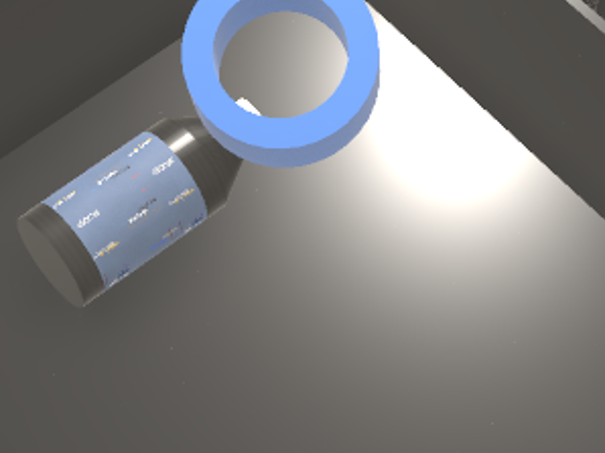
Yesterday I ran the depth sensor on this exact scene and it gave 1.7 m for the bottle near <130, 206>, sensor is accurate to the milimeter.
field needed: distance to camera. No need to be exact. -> 1.7 m.
